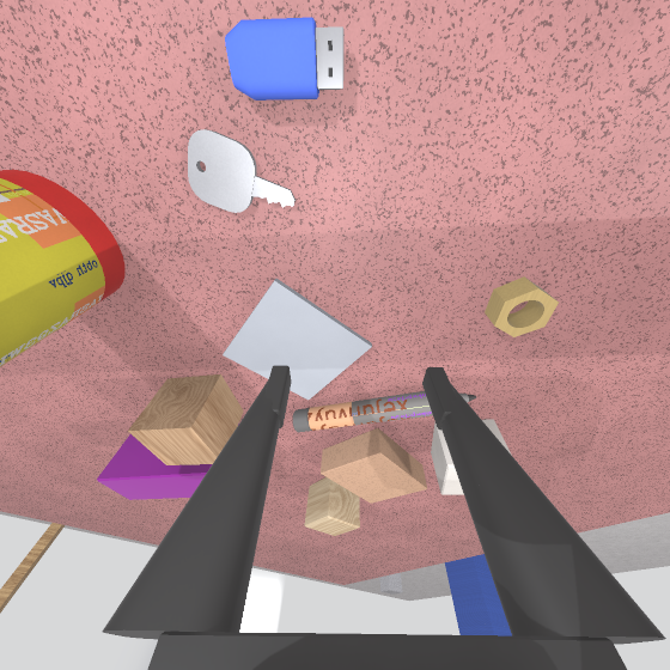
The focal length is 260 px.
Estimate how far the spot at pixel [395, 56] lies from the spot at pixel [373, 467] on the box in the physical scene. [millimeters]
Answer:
approximately 245 mm
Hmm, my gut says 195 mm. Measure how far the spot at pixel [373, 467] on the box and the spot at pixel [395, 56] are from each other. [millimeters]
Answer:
approximately 245 mm
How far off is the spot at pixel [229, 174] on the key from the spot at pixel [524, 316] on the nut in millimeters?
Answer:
approximately 163 mm
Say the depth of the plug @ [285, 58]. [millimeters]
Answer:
approximately 84 mm
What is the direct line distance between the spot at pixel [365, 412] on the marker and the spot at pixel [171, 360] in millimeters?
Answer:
approximately 145 mm
